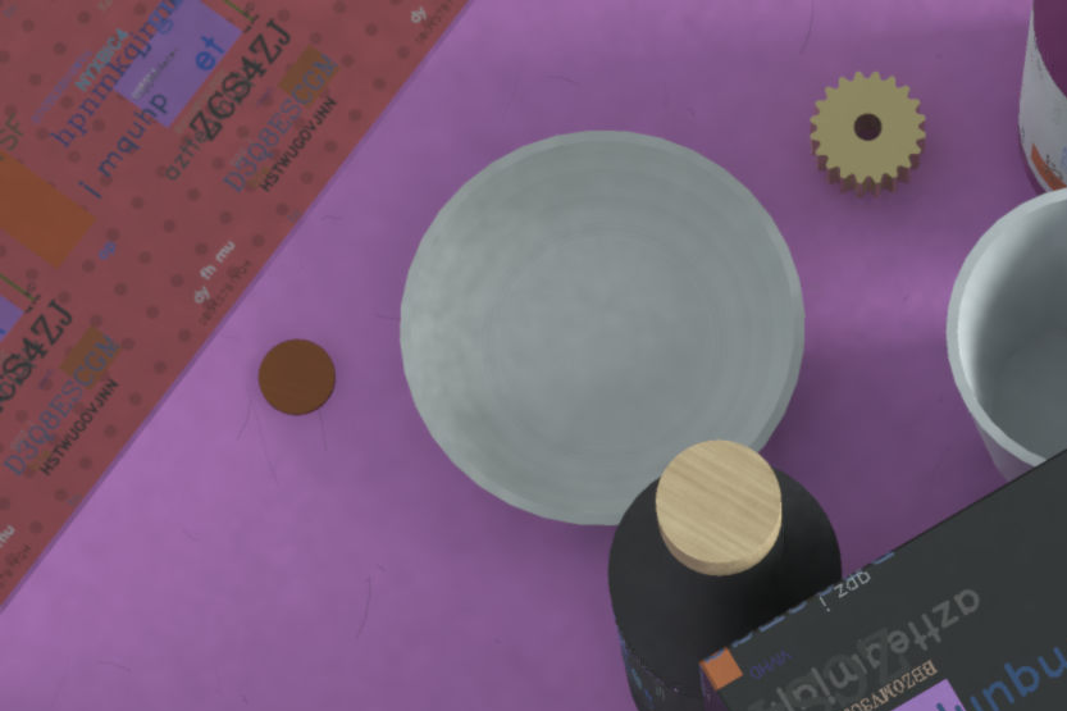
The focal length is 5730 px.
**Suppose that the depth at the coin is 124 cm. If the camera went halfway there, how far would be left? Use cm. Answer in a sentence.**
That comes to 62 cm.

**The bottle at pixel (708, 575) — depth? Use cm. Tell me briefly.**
107 cm.

